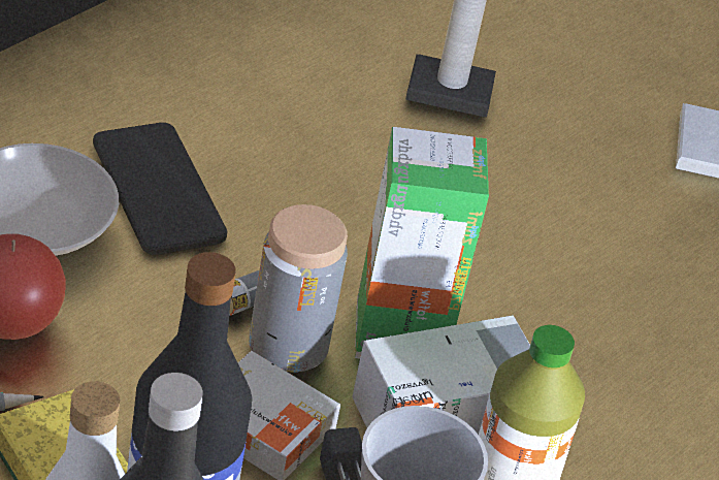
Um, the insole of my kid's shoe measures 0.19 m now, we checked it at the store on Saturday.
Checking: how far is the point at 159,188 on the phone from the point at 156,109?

approximately 0.11 m

